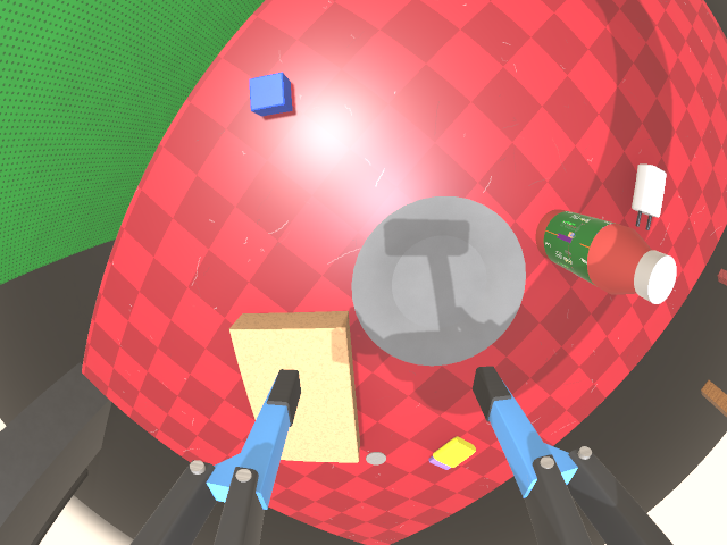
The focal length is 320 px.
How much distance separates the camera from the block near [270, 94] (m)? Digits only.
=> 0.198
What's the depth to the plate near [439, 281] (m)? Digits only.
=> 0.261
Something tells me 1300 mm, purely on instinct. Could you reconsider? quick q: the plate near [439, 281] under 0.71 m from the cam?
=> yes
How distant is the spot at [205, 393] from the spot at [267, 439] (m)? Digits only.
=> 0.282
